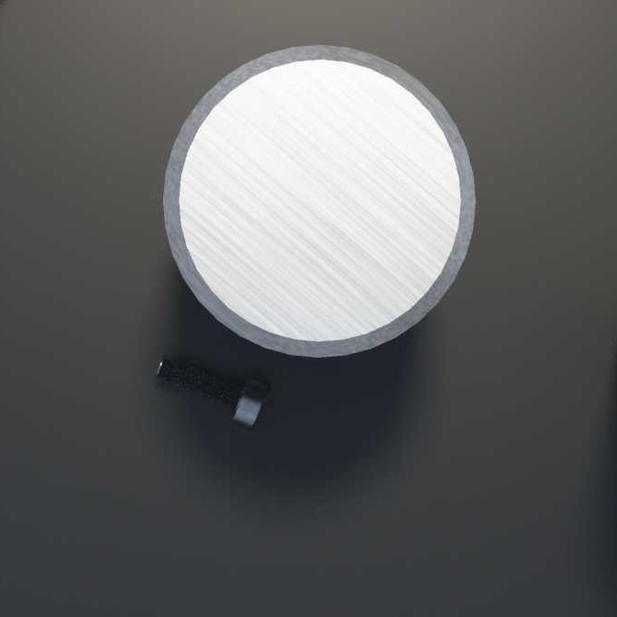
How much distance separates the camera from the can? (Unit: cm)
The camera is 38 cm from the can.
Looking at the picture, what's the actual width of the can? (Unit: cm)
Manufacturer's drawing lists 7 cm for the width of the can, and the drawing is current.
7 cm
